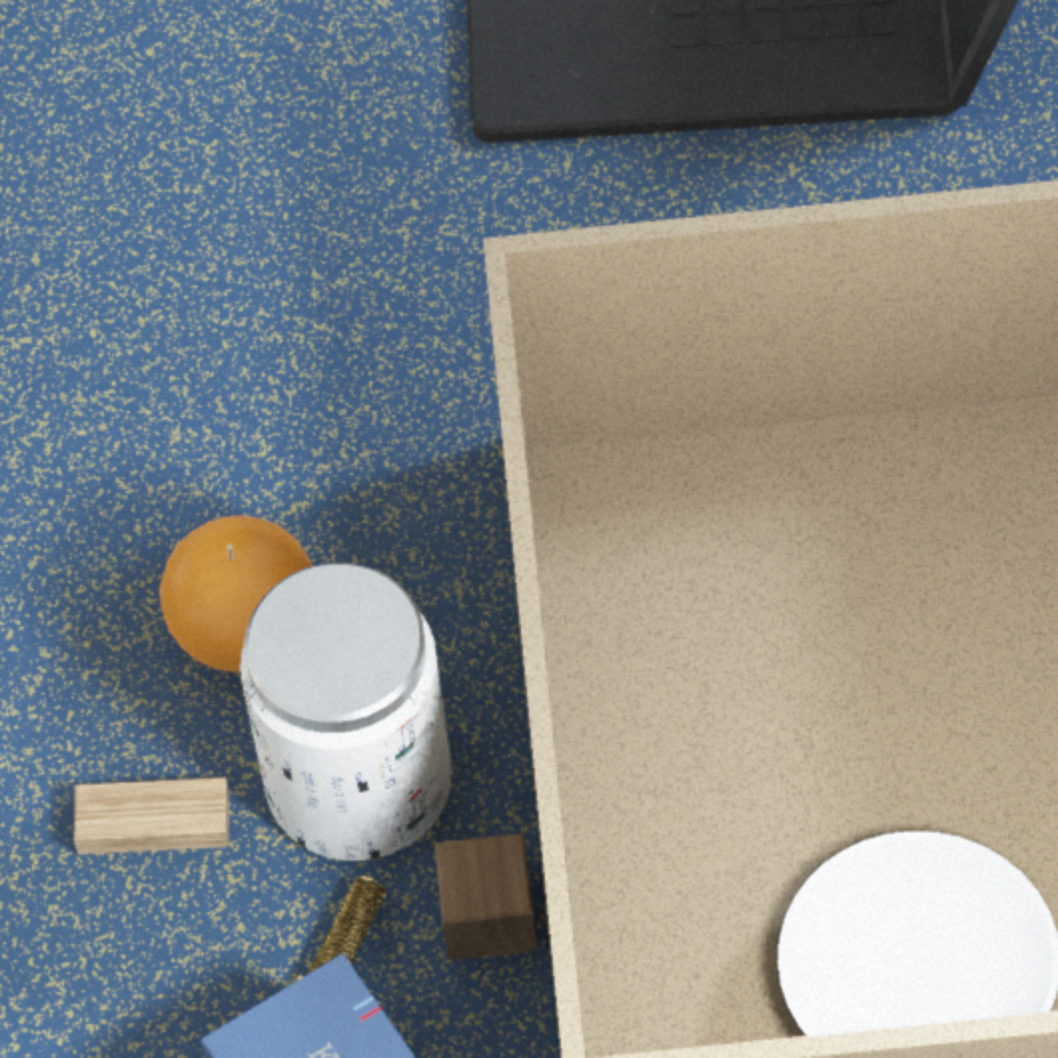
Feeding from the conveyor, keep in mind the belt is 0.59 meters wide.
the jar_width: 0.08 meters
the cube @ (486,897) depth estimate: 2.23 meters
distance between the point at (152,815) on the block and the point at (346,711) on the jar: 0.15 meters
